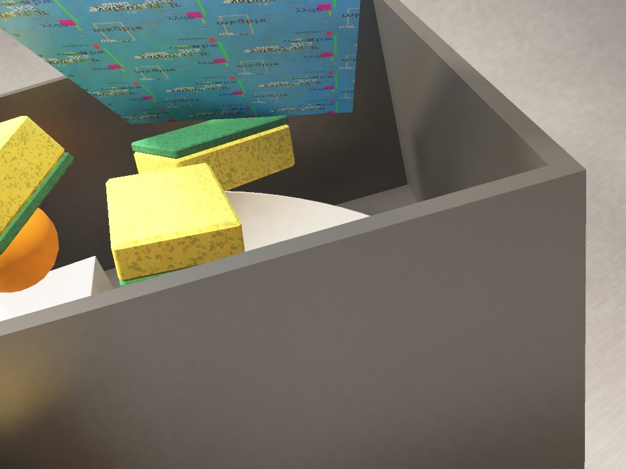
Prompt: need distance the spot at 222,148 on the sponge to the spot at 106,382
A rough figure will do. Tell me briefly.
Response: Close to 20 centimeters.

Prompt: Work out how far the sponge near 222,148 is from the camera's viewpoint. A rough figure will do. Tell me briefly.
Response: Close to 39 centimeters.

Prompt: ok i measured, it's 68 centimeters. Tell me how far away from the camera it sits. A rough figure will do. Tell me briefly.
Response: 68 centimeters.

